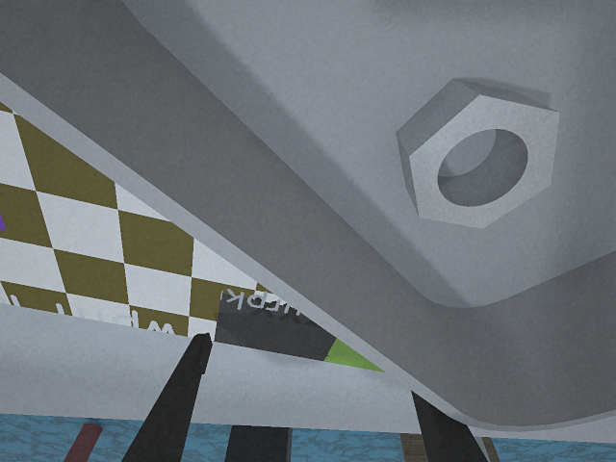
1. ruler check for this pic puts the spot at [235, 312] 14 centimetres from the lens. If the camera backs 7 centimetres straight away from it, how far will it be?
21 centimetres
